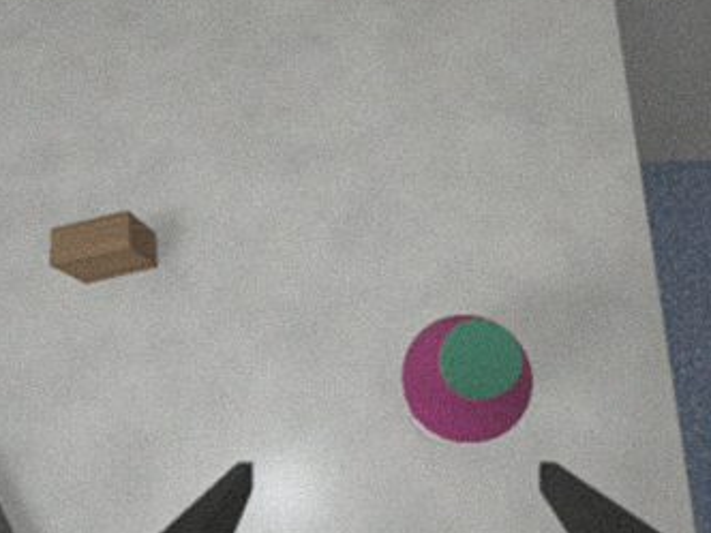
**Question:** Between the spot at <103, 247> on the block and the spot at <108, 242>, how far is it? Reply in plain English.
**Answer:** 0.4 cm or so.

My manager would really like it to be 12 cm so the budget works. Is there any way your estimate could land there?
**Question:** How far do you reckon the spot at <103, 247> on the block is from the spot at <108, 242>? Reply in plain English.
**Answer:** approx 0.4 cm

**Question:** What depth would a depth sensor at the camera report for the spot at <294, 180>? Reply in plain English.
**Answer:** Somewhere near 38.7 cm.

